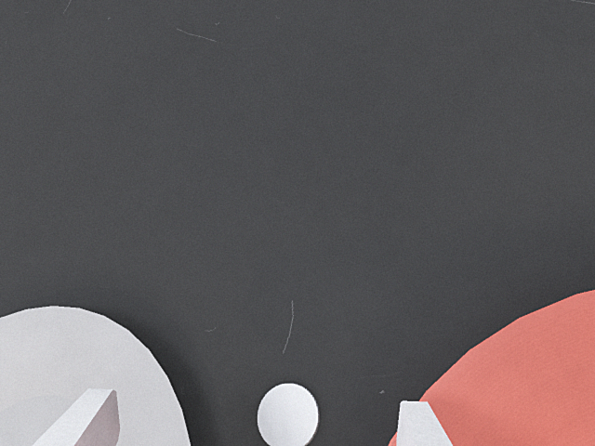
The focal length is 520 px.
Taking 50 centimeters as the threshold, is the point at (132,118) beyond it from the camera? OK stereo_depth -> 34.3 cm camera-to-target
no
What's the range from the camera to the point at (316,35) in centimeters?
32.4
